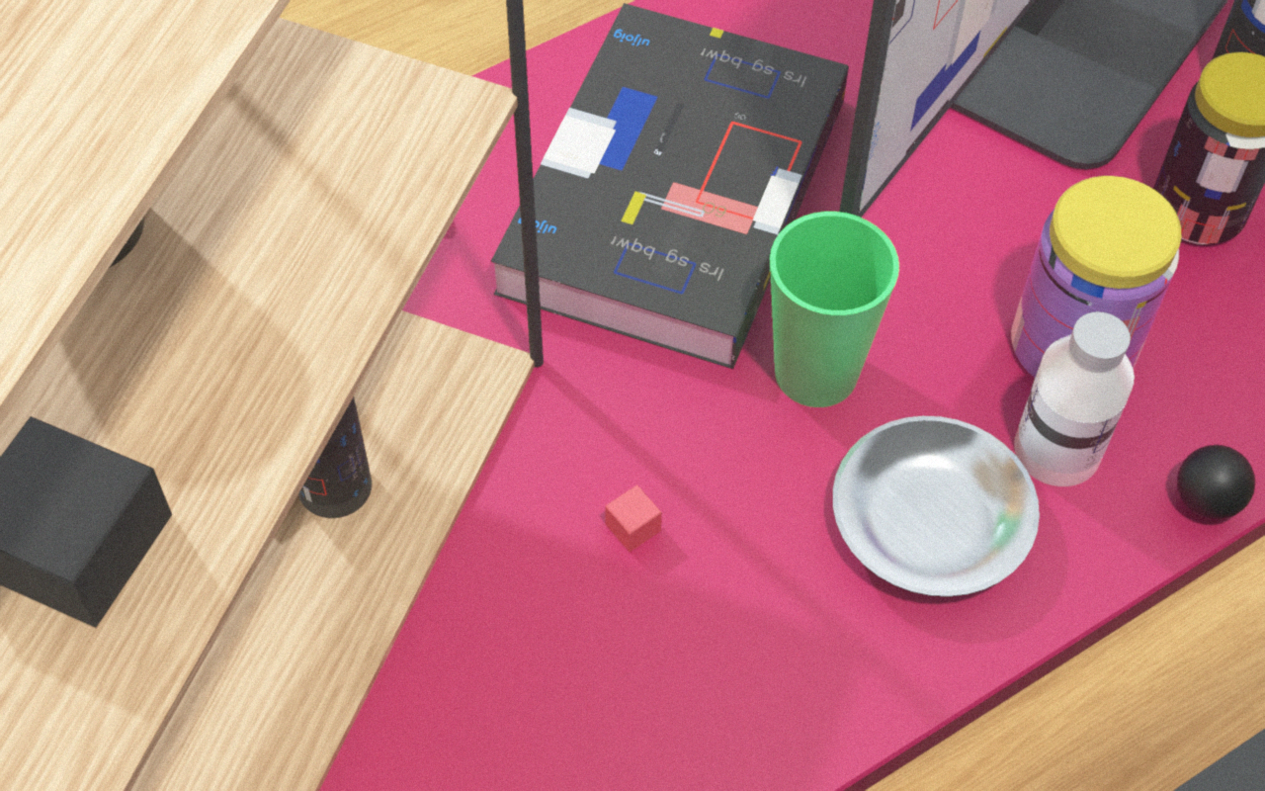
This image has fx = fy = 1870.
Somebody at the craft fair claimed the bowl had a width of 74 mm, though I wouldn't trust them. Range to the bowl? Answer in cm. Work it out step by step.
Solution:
Actual size ≈ 11.5 cm
Opposite edges: (838, 470), (1033, 541)
Size in the image = √((1033 - 838)² + (541 - 470)²) = 208 px
Depth = focal length × actual size / size in the image = 1870 × 11.5 / 208 = 103.4 cm
